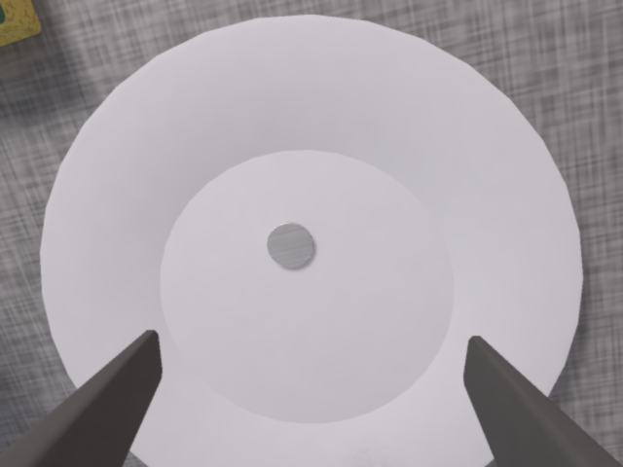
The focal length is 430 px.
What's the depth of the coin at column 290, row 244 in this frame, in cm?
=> 21.6
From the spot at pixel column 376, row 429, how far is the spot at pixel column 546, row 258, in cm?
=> 12.8
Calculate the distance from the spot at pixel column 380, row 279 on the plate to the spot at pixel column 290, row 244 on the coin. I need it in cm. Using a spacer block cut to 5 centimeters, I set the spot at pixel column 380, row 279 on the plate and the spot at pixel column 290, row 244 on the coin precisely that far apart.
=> 5
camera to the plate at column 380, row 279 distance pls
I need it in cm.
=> 22.5
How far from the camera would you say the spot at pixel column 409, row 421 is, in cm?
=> 24.2
